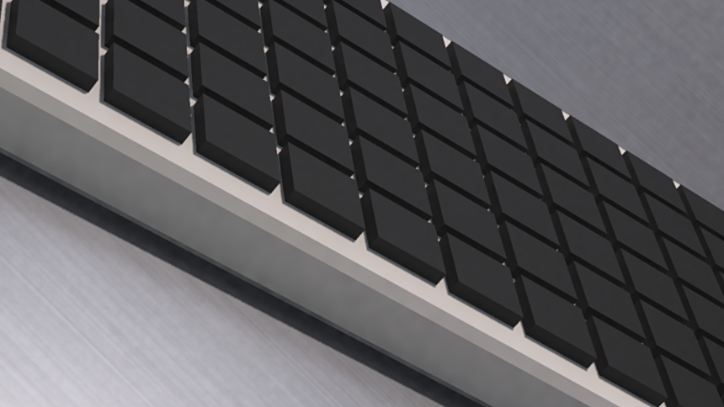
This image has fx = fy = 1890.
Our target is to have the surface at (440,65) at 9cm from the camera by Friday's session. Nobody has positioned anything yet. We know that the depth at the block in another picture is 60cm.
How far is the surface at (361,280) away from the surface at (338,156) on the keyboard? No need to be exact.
3cm

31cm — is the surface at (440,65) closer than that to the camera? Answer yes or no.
No

